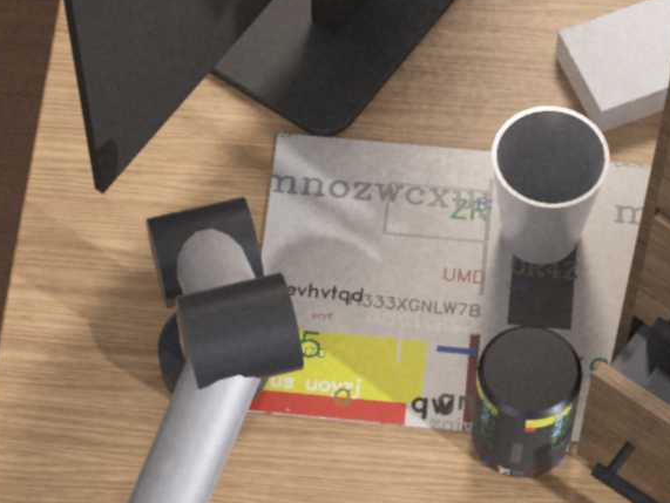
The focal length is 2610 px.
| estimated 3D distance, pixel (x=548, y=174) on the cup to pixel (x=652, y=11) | 0.18 metres |
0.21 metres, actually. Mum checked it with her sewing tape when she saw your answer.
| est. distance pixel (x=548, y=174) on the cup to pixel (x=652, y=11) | 0.21 metres |
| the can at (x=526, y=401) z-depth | 2.19 metres |
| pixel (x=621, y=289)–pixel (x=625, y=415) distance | 0.24 metres |
